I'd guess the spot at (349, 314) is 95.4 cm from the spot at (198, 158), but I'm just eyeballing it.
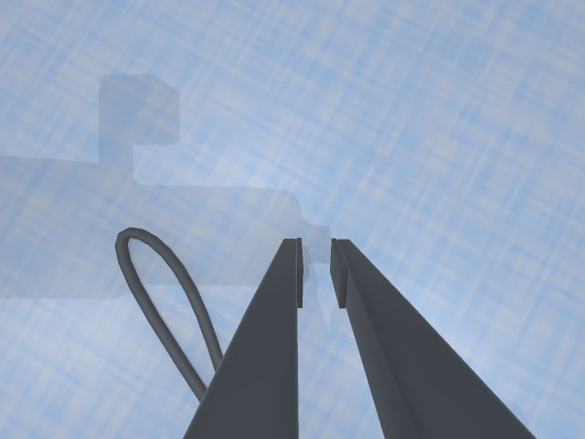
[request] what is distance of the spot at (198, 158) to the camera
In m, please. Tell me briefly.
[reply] It's roughly 0.149 m from the lens.
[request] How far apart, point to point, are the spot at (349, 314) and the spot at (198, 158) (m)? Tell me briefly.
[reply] 0.106 m
